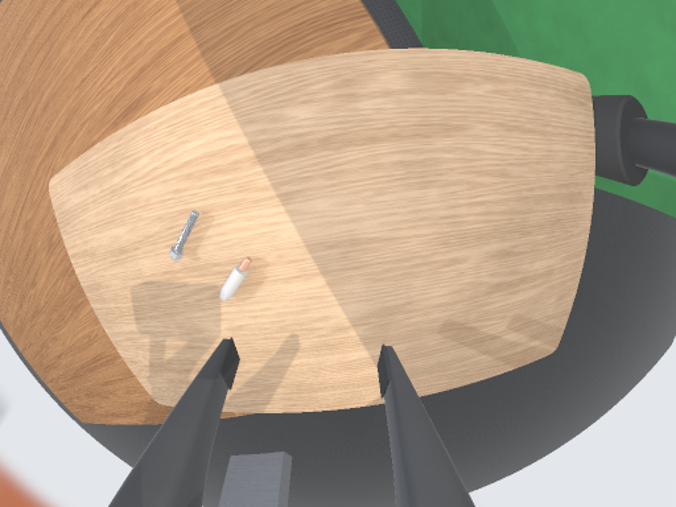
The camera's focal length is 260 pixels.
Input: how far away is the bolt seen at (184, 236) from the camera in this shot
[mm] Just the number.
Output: 161
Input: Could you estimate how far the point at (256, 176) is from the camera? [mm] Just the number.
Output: 155
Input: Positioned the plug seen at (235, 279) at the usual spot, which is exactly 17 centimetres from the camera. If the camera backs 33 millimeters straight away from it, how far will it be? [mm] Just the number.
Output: 203
